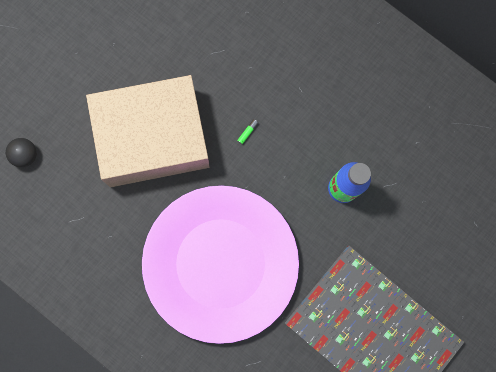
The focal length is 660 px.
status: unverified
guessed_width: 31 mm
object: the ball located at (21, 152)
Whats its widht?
Roughly 46 mm.
